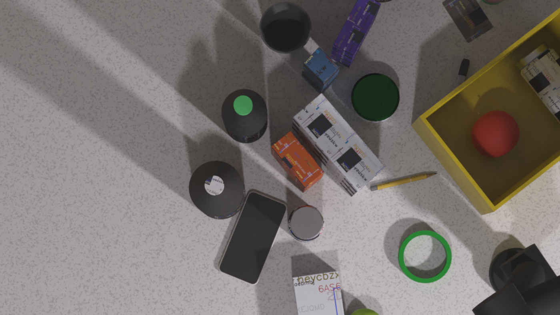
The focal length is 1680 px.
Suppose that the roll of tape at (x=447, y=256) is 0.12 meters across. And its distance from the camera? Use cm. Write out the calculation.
Actual size ≈ 12.0 cm, as given
Edges: (398, 256), (451, 256)
Size in the image = 451 − 398 = 53 px
Depth = focal length × actual size ÷ size in the image = 1680 × 12.0 ÷ 53 = 380.4 cm
